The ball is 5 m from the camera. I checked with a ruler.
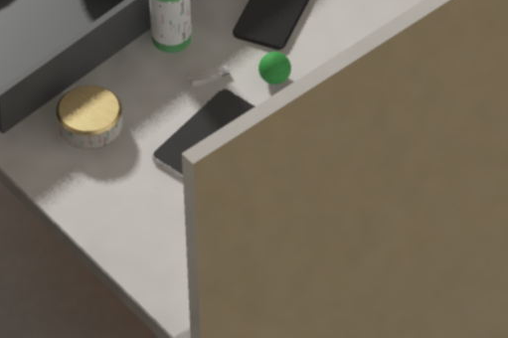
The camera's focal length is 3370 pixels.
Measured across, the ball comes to 0.05 m.
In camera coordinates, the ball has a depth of 5 m.
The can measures 0.1 m across.
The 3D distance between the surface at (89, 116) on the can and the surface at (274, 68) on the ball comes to 0.29 m.
